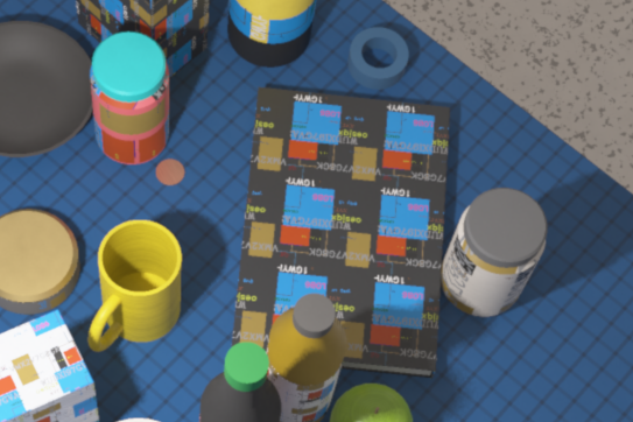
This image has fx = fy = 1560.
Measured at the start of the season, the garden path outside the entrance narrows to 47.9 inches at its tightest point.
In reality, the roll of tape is 2 inches wide.
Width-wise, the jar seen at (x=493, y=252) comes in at 2.7 inches.
